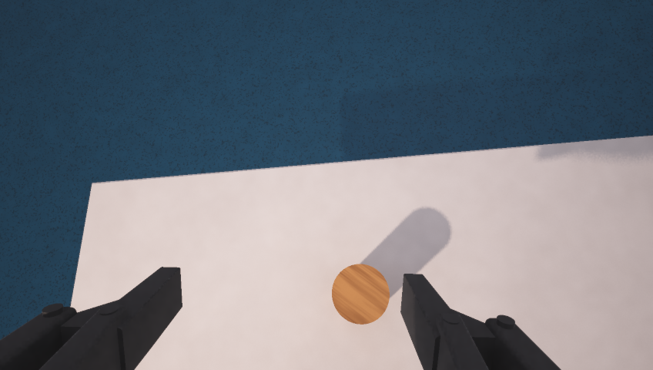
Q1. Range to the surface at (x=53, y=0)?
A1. Approximately 137.7 cm

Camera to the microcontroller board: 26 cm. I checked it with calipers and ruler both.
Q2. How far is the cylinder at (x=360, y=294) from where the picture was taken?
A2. Approximately 20.8 cm

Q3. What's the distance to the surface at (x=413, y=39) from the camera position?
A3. Approximately 114.8 cm

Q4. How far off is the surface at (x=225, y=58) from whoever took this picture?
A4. Approximately 120.2 cm

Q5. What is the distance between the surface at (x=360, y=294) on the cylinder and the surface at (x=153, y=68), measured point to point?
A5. Approximately 129.3 cm

